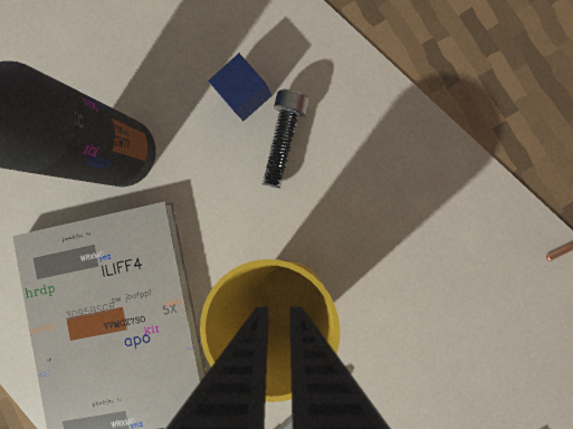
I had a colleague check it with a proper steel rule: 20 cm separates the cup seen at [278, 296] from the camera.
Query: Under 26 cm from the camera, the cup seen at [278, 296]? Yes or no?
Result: Yes.
